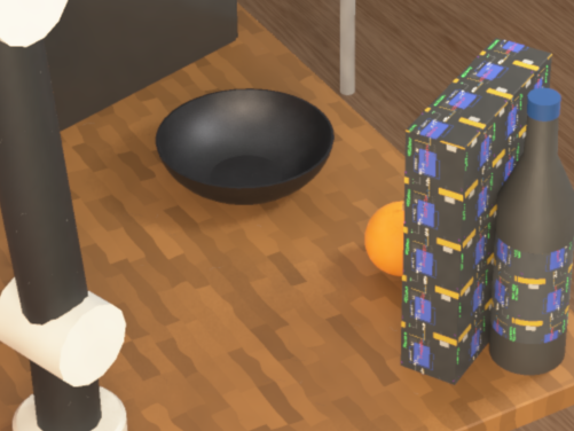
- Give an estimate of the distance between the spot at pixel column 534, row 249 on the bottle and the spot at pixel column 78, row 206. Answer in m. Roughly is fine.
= 0.6
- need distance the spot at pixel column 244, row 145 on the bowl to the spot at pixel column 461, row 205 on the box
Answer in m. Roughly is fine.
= 0.5
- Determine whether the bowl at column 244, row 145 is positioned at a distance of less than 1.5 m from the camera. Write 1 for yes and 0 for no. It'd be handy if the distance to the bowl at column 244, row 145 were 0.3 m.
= 0
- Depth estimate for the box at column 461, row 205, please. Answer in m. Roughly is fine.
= 1.9
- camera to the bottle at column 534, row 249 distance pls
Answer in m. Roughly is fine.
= 1.9
